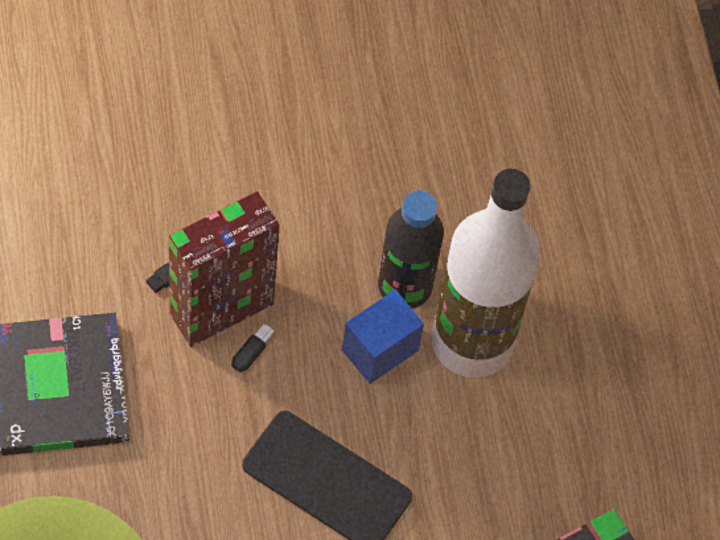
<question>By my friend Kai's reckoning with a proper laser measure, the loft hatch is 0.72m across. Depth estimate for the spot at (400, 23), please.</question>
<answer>Depth: 2.42m.</answer>
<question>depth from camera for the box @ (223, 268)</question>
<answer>Depth: 2.14m.</answer>
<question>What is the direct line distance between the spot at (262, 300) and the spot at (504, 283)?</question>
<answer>About 0.27m, straight-line.</answer>
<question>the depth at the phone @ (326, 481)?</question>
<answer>The depth is 2.19m.</answer>
